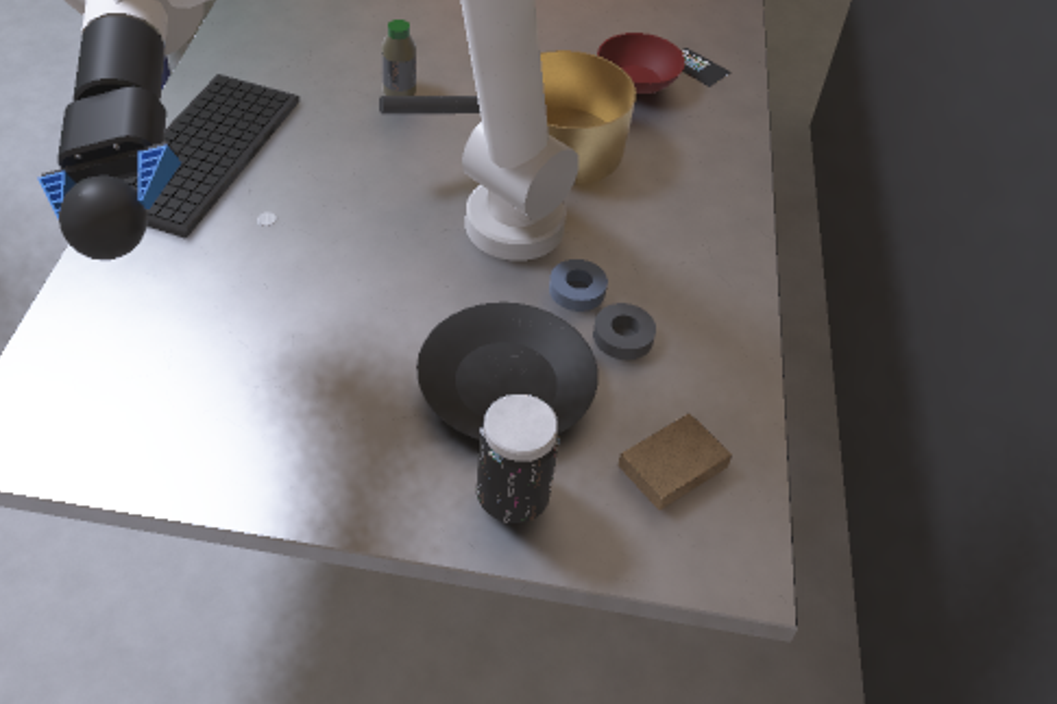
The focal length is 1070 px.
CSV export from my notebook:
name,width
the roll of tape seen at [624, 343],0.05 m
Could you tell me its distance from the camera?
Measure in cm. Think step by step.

True size = 5.0 cm (as stated)
Edges: (593, 331), (654, 331)
Size in the image = 654 - 593 = 61 px
Distance from the camera = focal length * true size / size in the image = 1070 * 5.0 / 61 = 87.7 cm
